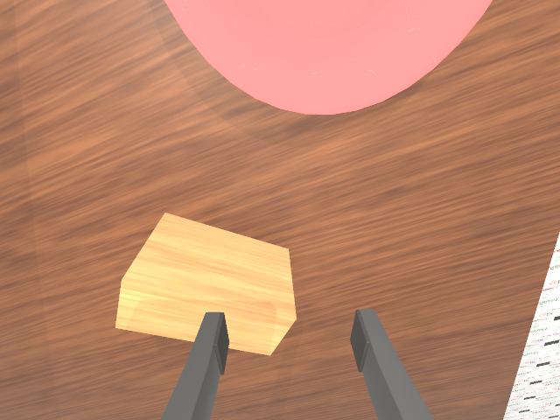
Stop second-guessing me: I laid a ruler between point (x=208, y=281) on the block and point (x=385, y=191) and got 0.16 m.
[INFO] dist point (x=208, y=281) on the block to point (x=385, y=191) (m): 0.16
